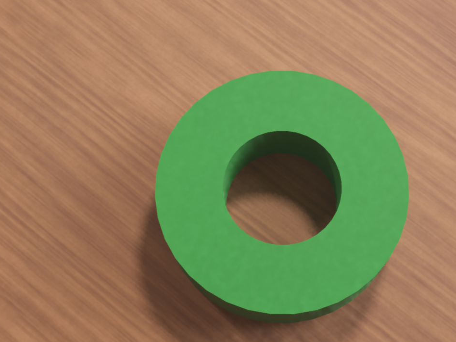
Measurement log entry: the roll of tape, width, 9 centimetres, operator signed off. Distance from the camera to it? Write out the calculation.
Actual size = 9.0 cm, as given
Edge pixels: (174, 254), (393, 135)
Size in pixels = sqrt((393 - 174)^2 + (254 - 135)^2) = 249 px
Focal length ≈ 800 px
Depth = focal length * actual size / size in pixels = 800 * 9.0 / 249 = 28.9 cm
